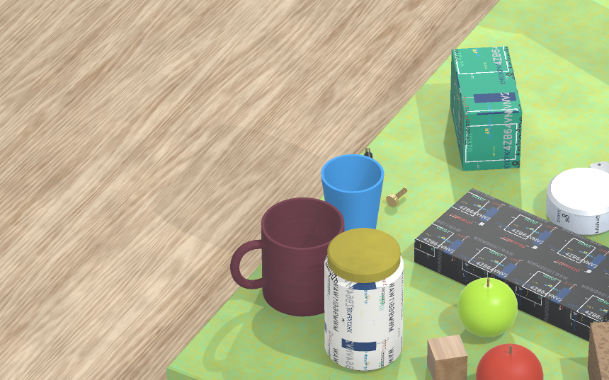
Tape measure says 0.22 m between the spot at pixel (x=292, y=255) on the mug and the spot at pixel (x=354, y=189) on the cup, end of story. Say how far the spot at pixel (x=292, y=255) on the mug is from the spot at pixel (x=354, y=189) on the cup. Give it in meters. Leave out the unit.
0.22

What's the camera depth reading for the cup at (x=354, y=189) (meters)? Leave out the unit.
4.49

